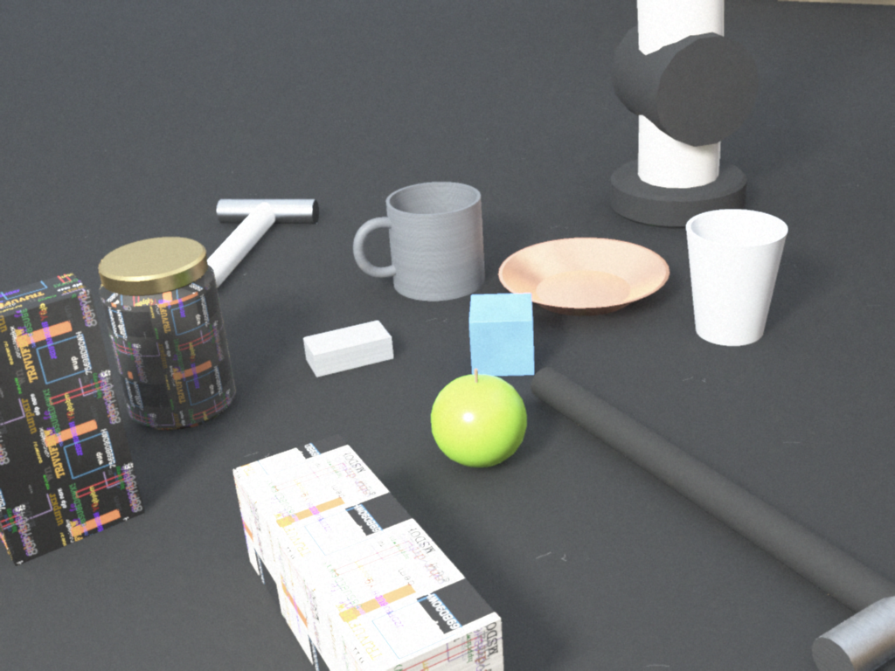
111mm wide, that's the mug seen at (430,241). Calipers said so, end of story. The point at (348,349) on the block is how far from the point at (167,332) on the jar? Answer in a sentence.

It comes to 147mm.

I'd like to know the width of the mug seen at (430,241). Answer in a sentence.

No need to estimate: it's 111mm.

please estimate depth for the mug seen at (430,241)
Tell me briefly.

881mm.

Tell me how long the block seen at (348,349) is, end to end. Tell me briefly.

67mm.

